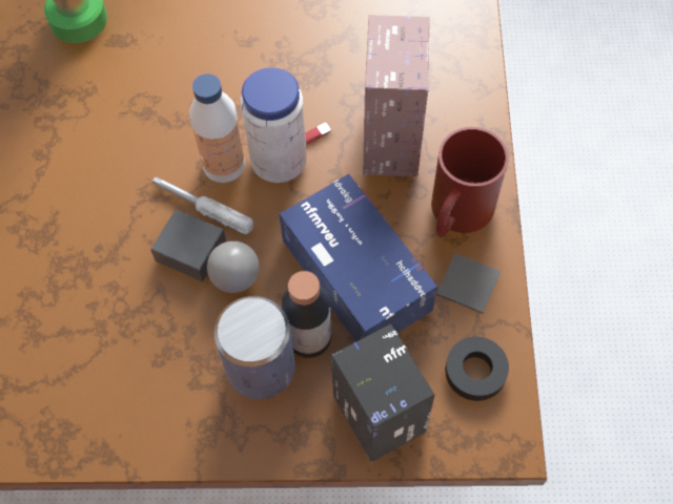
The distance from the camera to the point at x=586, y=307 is 1.762 m.
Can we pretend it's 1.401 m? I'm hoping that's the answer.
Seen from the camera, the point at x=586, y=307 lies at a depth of 1.762 m.
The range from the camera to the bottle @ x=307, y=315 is 0.961 m.
